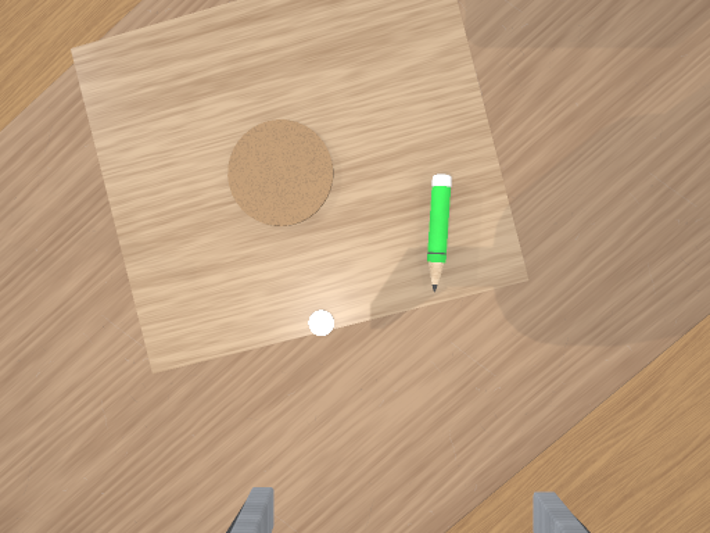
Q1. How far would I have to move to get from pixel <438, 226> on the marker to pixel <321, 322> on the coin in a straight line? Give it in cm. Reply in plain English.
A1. Measured in 3D, the distance from pixel <438, 226> on the marker to pixel <321, 322> on the coin is 13 centimeters.

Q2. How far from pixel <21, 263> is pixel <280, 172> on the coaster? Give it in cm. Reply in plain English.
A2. The direct distance between pixel <280, 172> on the coaster and pixel <21, 263> works out to 25.1 centimeters.

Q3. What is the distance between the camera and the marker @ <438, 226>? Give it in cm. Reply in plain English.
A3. In camera coordinates, the marker @ <438, 226> has a depth of 34.4 centimeters.

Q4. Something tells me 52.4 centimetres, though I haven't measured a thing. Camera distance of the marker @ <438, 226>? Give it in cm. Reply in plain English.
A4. Seen from the camera, the marker @ <438, 226> lies at a depth of 34.4 centimeters.

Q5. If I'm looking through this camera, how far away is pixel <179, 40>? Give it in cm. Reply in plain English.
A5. Seen from the camera, pixel <179, 40> lies at a depth of 36.9 centimeters.

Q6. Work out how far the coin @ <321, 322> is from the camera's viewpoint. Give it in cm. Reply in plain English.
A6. In camera coordinates, the coin @ <321, 322> has a depth of 36.3 centimeters.

